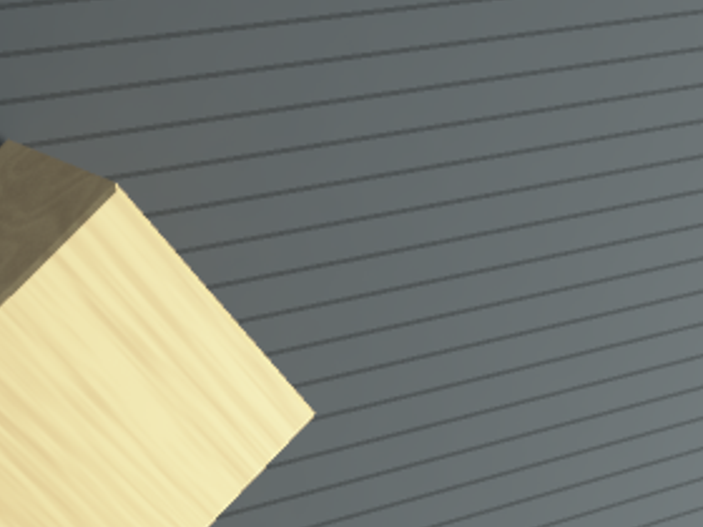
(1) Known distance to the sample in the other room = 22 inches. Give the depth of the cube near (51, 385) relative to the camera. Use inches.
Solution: Approximately 9.2 inches
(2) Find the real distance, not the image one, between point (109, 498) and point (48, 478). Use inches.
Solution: Approximately 0.5 inches
